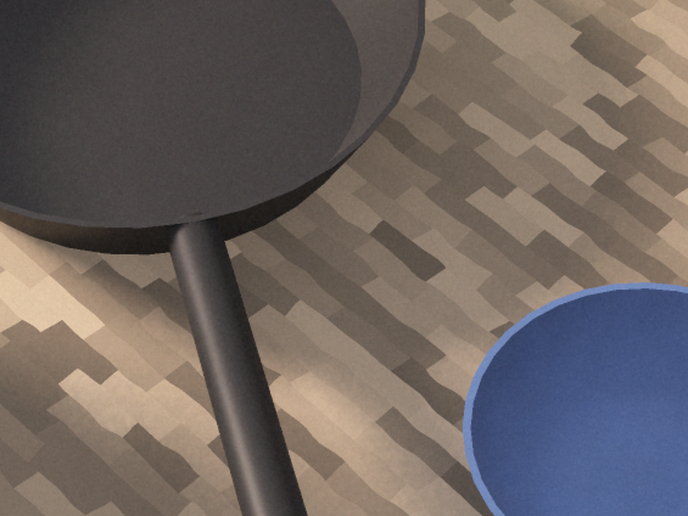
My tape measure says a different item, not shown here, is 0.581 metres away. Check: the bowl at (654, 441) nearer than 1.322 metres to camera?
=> Yes.
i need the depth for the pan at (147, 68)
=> 1.087 metres.
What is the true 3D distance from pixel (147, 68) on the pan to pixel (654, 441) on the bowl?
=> 0.285 metres.
